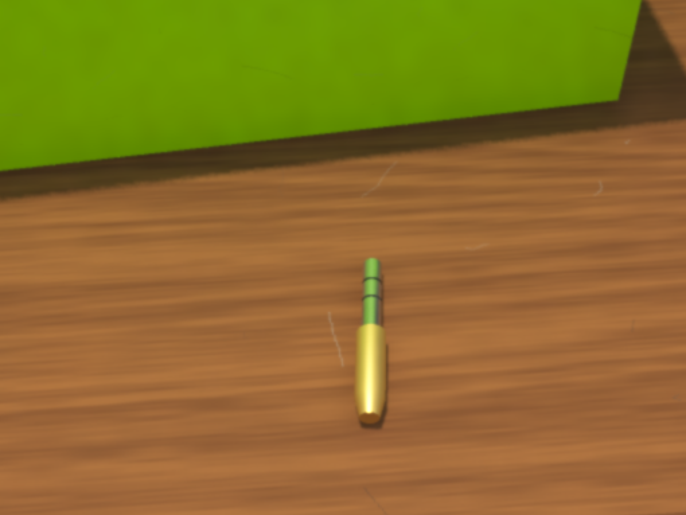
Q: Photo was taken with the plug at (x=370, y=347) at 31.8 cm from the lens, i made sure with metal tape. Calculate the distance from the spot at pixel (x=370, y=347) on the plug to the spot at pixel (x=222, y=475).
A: About 5.2 cm
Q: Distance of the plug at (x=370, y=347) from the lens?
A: 31.8 cm
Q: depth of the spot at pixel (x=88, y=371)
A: About 32.3 cm
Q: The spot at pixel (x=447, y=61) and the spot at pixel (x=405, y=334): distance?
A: About 9.3 cm
